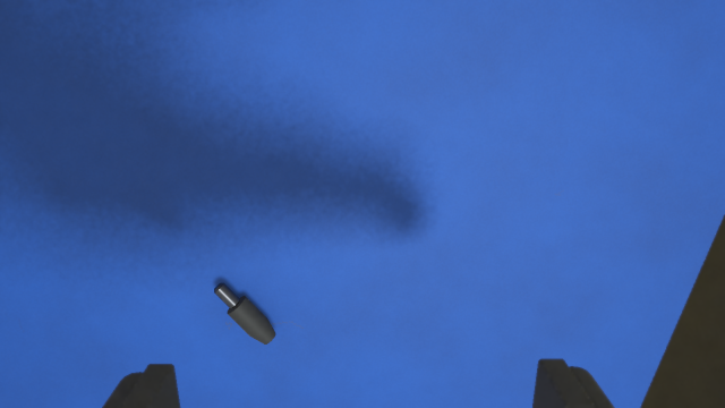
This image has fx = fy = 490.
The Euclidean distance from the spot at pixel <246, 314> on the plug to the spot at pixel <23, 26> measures 13.2 centimeters.
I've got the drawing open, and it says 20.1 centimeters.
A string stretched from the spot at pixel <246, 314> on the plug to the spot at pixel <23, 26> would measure 20.1 centimeters.
